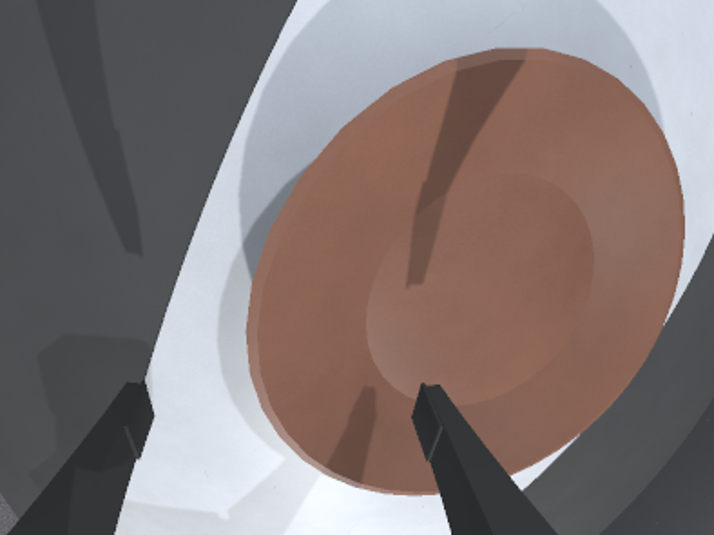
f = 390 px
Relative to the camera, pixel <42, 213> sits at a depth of 4 inches.
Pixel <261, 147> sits 4 inches from the camera.
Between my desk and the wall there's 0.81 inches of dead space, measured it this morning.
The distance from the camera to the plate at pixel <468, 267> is 5 inches.
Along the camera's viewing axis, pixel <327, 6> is 3 inches out.
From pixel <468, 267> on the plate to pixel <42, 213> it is 6 inches.
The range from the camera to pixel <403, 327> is 5 inches.
